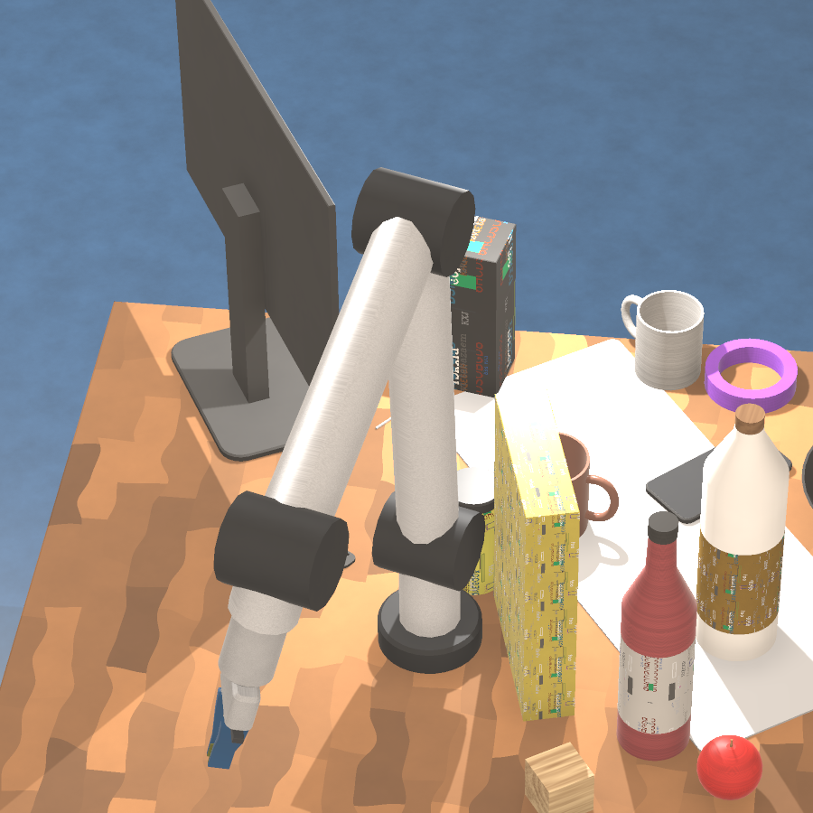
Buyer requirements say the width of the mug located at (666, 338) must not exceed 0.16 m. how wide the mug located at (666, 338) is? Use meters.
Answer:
0.08 m.
